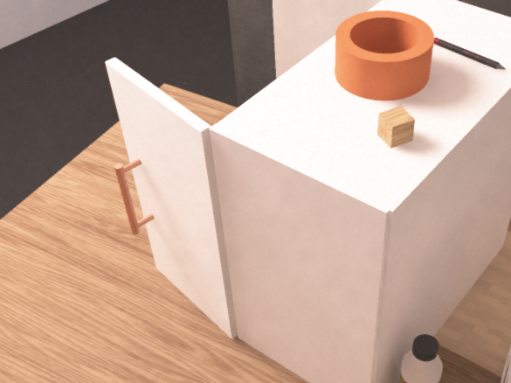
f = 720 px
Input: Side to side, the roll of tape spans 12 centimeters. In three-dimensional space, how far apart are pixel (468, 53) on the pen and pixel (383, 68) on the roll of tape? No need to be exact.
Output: 16 centimeters
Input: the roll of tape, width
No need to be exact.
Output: 12 centimeters
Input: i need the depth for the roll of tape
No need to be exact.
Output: 87 centimeters
